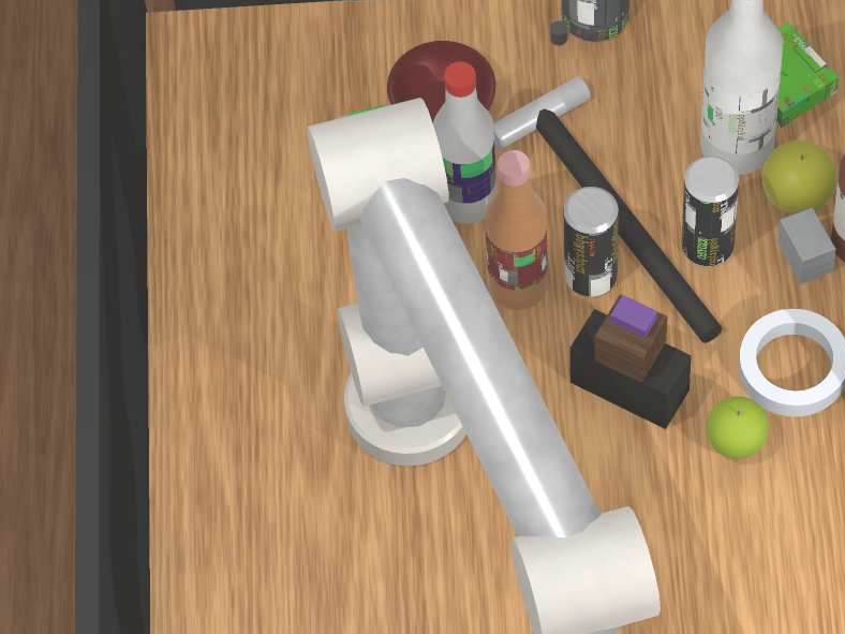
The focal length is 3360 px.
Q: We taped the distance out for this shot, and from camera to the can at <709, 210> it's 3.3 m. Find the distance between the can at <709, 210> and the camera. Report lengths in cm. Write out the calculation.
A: Distance = 330.0 cm (as stated)
No estimate is needed, so the answer is 330.0 cm.
